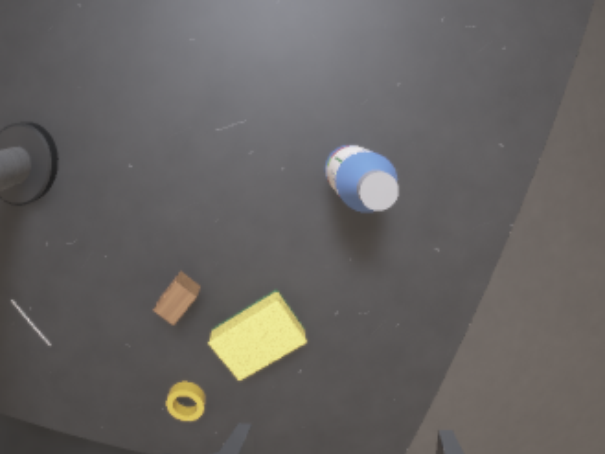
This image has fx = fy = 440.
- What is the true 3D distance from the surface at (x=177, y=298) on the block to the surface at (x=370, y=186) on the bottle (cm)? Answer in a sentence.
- Between the surface at (x=177, y=298) on the block and the surface at (x=370, y=186) on the bottle, the distance is 24.4 centimeters.
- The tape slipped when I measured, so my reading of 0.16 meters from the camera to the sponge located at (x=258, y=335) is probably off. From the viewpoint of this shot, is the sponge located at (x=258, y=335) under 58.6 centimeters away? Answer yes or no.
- yes
